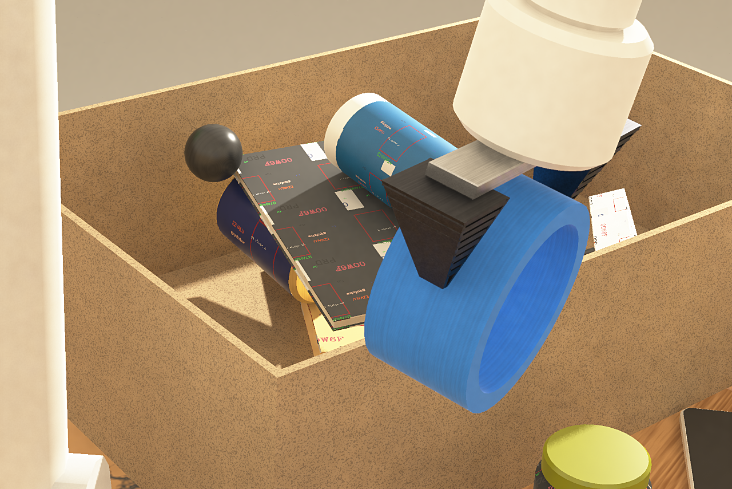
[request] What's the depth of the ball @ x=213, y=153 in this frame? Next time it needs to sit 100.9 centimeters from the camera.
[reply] around 114.7 centimeters
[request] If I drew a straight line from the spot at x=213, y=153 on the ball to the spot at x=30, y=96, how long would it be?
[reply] around 47.7 centimeters
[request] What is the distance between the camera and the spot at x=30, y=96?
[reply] around 67.2 centimeters
